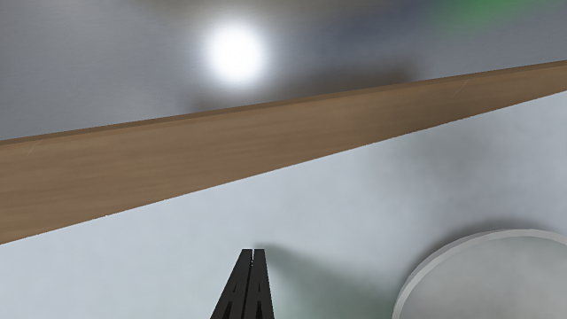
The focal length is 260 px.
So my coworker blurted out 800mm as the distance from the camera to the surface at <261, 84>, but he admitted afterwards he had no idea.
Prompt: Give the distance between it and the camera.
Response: About 701mm from the camera.

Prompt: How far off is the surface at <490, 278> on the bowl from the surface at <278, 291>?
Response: Straight line: 100mm.

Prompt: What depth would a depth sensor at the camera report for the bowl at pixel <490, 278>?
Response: Roughly 120mm from the viewpoint.

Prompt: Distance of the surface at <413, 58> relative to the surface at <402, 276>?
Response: About 707mm.

